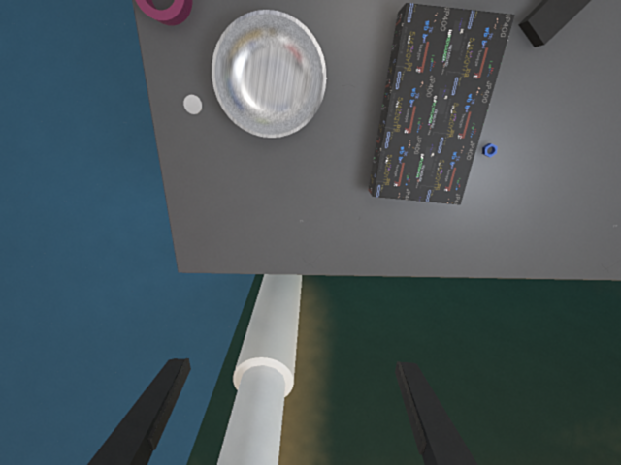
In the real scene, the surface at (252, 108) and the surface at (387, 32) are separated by 15.5 centimetres, point to point.
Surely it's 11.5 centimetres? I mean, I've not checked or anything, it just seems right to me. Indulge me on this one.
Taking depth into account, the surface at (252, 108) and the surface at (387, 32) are 15.5 centimetres apart.
